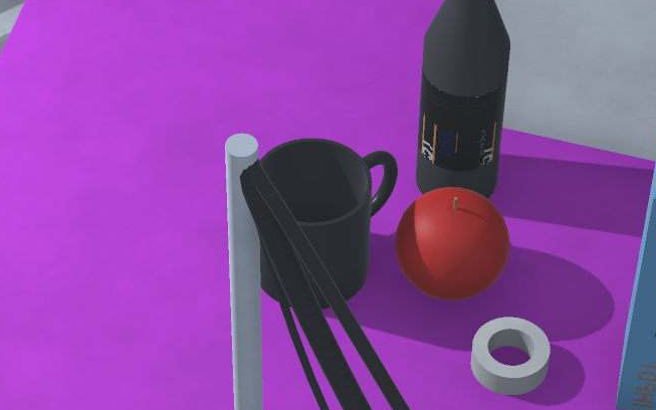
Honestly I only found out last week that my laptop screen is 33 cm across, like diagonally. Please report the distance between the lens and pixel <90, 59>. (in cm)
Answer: 169.1 cm
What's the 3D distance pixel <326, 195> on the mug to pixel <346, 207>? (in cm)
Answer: 1.6 cm
